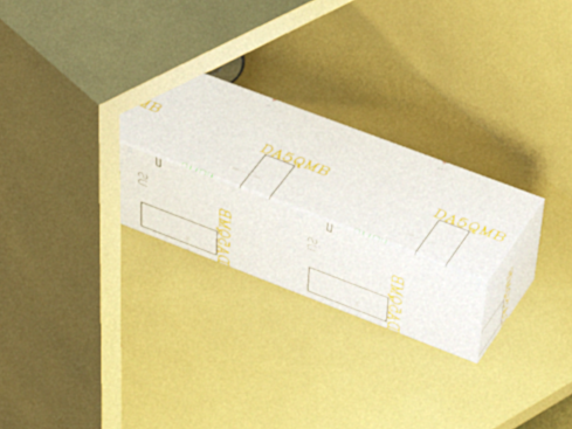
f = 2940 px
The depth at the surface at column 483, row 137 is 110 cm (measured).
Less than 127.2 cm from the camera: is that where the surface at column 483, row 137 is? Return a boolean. true
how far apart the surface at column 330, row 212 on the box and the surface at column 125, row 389 9.3 cm
